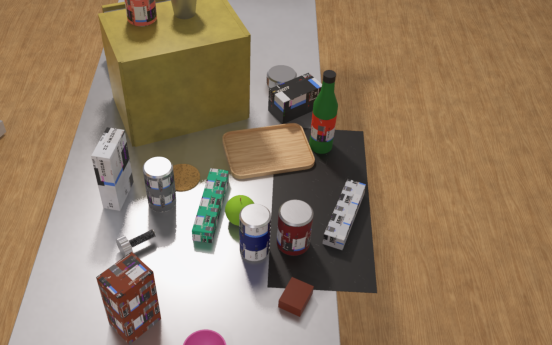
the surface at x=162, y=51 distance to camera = 147 cm
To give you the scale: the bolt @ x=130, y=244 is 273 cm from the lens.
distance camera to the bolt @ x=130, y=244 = 273 cm
